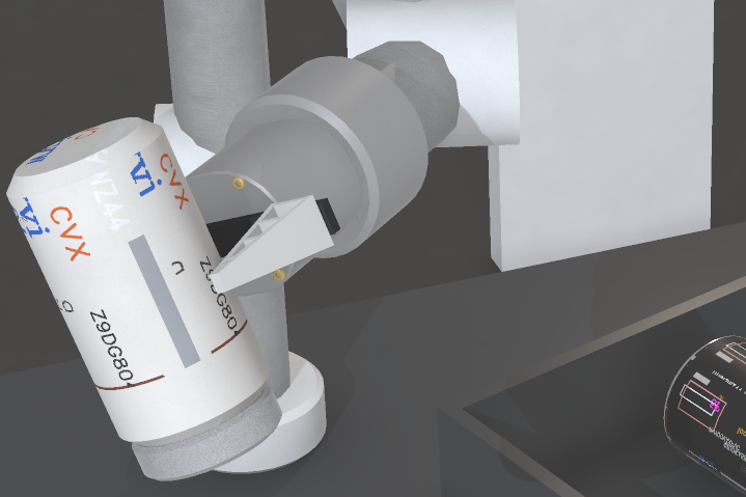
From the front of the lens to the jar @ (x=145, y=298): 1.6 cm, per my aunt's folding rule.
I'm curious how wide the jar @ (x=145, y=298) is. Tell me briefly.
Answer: Somewhere near 5.9 cm.
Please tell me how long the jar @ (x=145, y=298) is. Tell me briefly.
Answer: 13.7 cm or so.
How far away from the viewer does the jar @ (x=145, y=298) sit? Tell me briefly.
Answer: I think there's been a mix-up: it looks like 108.9 cm, not 1.6 cm.
